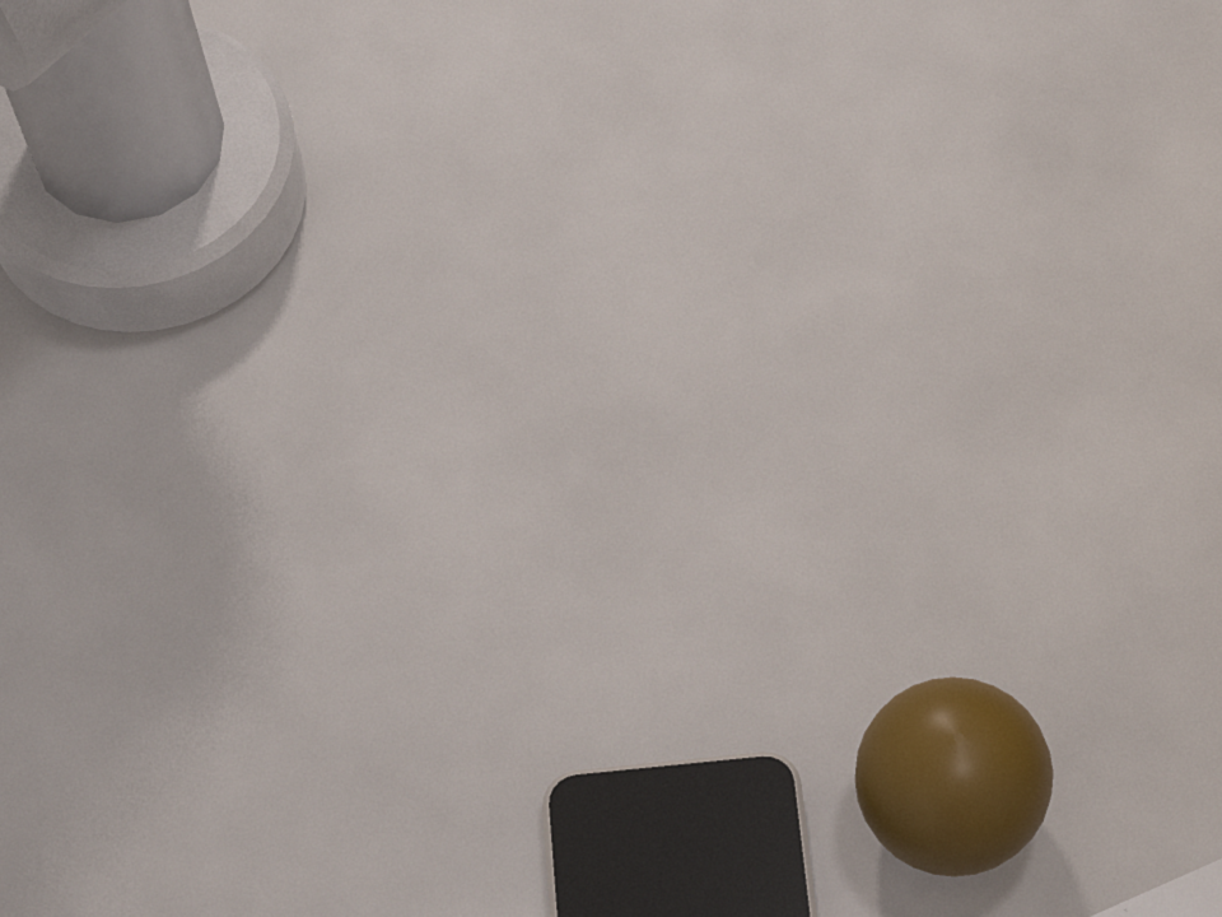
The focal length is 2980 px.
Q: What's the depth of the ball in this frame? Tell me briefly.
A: Close to 82.6 cm.
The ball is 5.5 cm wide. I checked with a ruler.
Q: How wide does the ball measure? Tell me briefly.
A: 5.5 cm wide.
